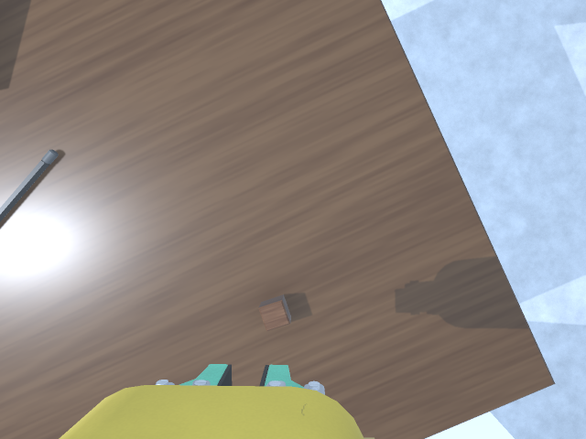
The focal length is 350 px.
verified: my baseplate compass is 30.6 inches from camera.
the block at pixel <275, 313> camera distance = 10.1 inches
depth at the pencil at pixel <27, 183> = 10.7 inches
